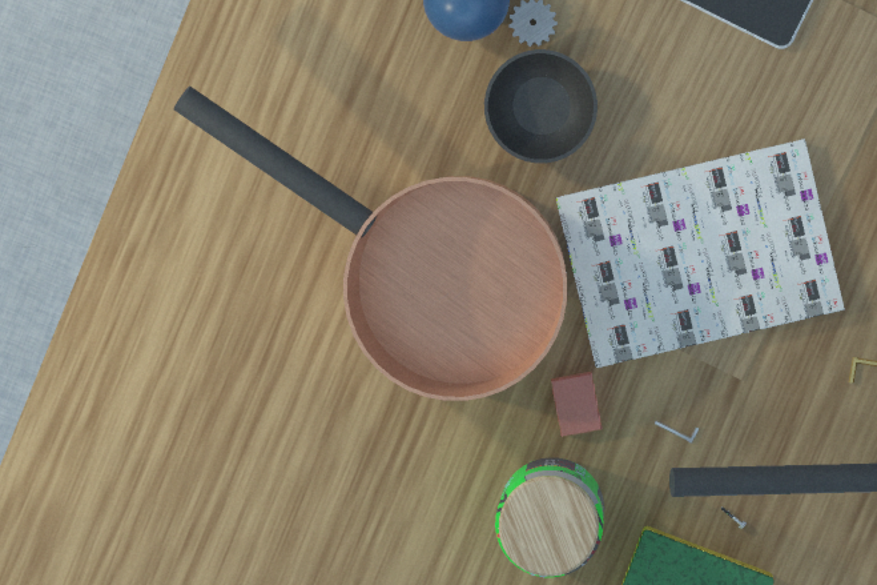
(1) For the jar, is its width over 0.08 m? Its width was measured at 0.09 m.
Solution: yes
